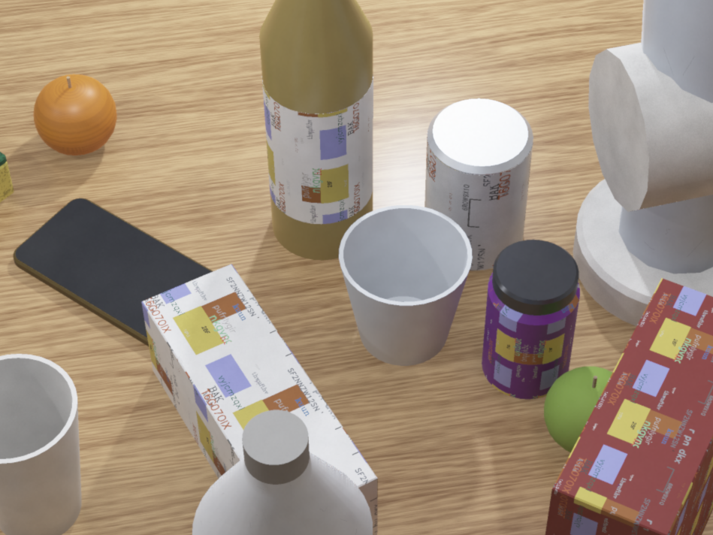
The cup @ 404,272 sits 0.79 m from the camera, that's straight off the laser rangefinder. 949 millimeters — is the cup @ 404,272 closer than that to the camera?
yes

